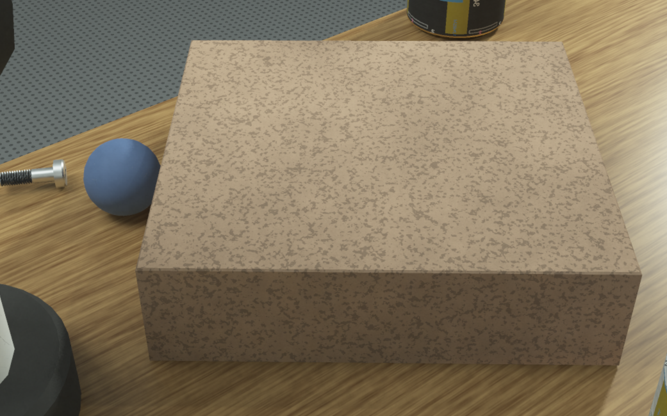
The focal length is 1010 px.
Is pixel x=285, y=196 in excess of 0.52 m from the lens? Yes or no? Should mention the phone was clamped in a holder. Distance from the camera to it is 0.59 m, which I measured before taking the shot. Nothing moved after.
yes

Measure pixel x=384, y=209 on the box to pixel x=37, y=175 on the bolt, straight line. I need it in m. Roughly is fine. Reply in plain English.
Straight line: 0.27 m.

